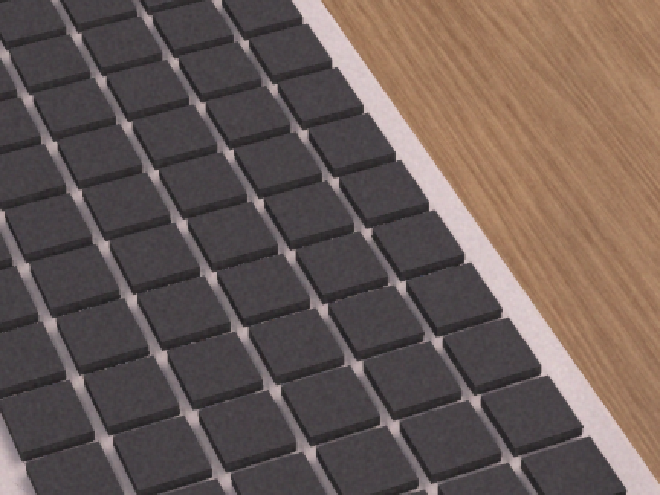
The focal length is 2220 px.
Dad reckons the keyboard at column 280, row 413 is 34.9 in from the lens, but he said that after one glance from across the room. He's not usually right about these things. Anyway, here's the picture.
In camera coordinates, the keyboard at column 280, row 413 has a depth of 18.4 in.
